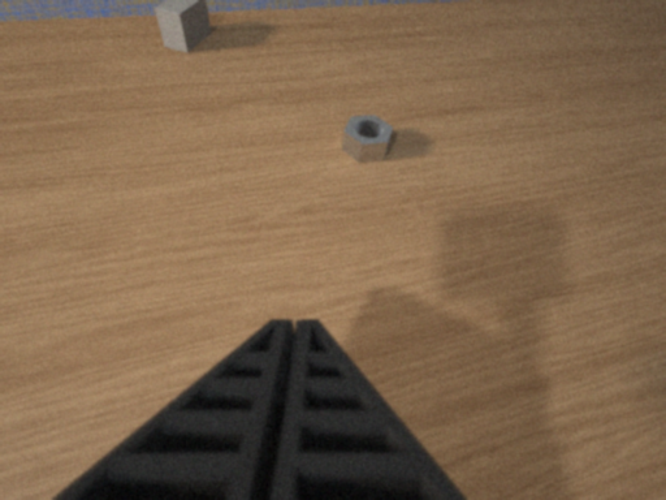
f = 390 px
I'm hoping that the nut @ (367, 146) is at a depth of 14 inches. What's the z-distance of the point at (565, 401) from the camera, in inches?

8

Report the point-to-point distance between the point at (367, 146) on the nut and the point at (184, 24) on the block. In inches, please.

8

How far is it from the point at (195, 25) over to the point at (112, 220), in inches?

9

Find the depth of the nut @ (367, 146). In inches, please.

11

